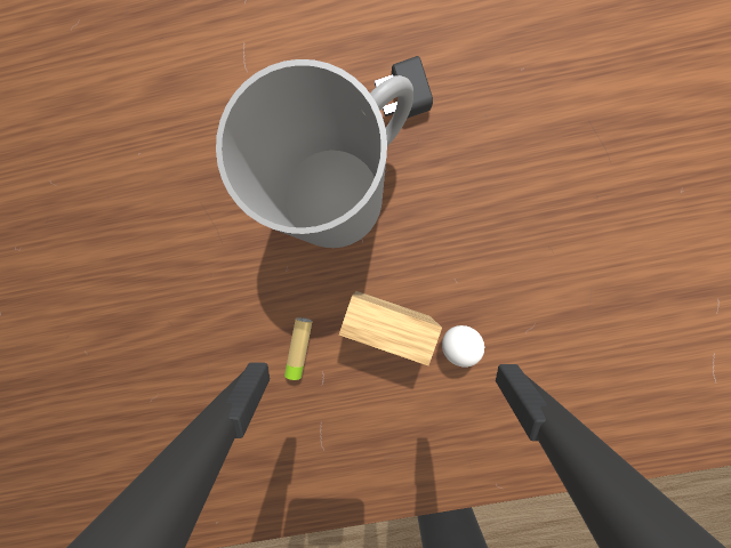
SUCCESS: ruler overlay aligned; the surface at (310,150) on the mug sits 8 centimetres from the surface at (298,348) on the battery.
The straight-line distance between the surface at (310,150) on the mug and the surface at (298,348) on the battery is 8 centimetres.
